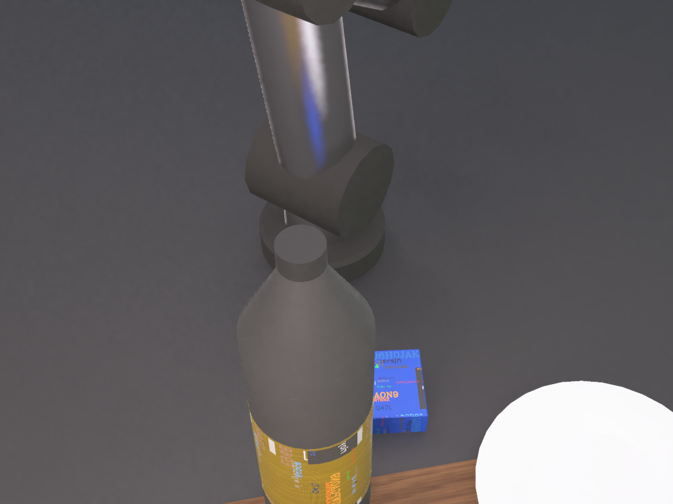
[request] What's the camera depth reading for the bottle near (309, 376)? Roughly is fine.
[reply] About 20 in
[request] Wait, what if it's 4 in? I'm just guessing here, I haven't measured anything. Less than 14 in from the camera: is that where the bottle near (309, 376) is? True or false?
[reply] False
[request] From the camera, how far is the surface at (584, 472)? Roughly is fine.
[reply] About 29 in
